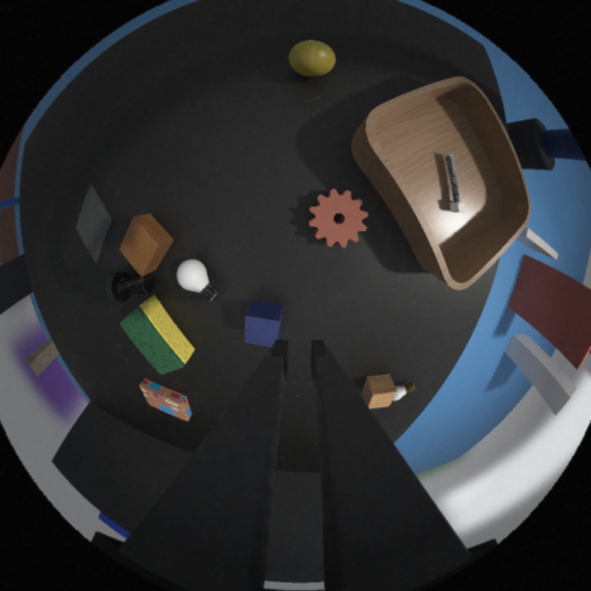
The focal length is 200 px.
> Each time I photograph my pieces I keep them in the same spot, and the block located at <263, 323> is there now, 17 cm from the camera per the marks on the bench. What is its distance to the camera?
17 cm
